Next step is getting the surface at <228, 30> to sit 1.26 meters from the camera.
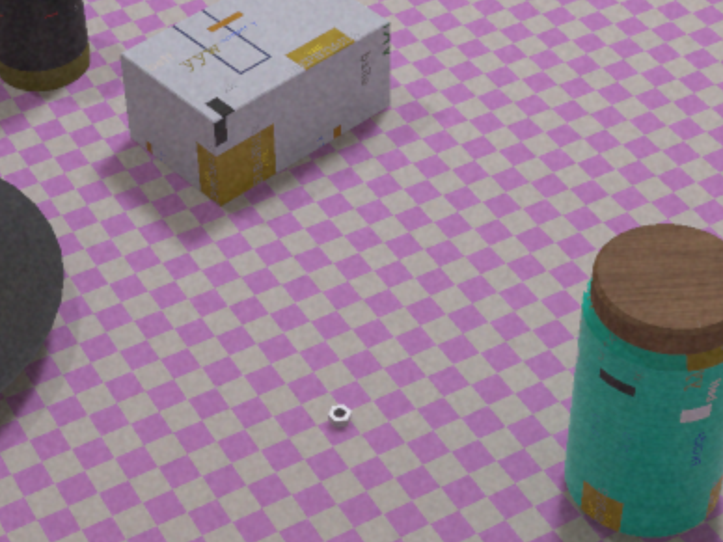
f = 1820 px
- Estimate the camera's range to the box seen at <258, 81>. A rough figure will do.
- approximately 0.96 meters
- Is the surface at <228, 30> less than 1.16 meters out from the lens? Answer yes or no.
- yes
